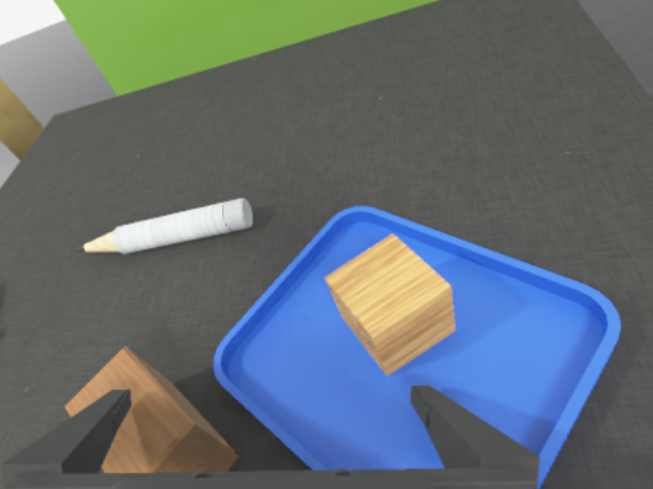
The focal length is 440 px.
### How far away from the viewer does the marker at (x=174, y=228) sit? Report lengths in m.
0.265 meters.

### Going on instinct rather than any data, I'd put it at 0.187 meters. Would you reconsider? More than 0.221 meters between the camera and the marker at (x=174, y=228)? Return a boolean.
True

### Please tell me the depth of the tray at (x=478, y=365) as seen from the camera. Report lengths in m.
0.182 meters.

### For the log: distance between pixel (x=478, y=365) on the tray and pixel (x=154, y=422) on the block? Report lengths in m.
0.126 meters.

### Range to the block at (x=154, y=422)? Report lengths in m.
0.155 meters.

